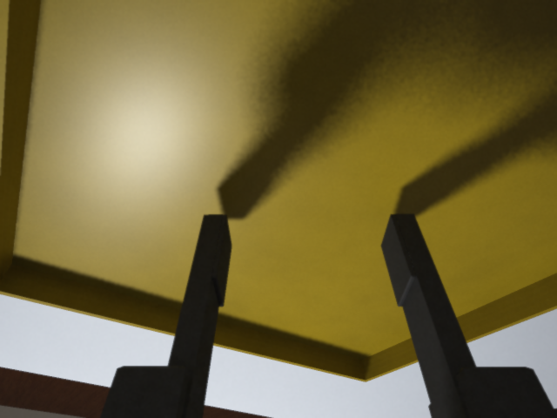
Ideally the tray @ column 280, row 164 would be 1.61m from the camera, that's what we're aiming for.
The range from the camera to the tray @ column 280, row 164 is 0.13m.
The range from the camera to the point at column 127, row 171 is 0.13m.
